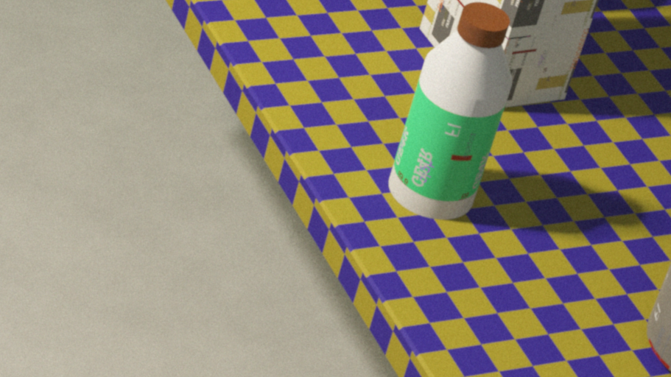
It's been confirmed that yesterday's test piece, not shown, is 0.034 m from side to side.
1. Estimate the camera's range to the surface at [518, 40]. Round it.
It's roughly 1.7 m from the lens.
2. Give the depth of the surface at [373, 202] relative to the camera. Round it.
About 1.6 m from the camera.
